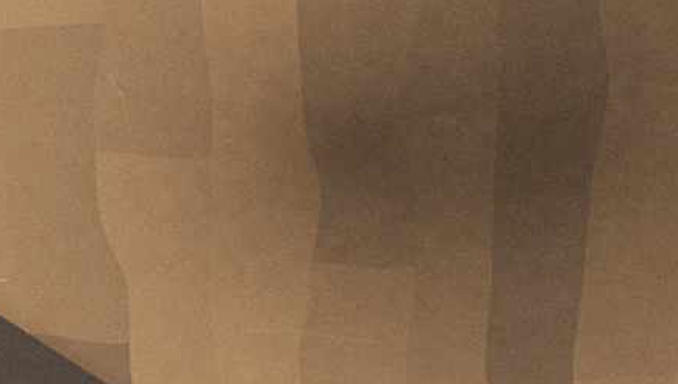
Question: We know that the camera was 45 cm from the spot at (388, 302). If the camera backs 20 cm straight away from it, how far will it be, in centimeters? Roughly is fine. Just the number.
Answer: 65

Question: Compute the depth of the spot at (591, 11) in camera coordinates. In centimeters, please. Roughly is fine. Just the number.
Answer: 41

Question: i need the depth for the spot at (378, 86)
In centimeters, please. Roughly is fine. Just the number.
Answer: 42

